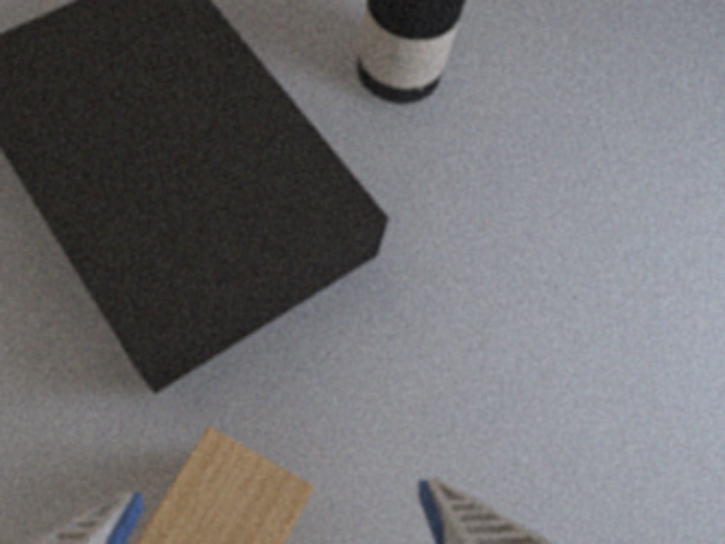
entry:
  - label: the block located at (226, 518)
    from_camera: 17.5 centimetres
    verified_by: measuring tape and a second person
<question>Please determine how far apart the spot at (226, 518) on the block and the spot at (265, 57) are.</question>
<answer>Straight line: 20.7 centimetres.</answer>
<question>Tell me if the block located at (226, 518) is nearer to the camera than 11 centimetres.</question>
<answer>No</answer>
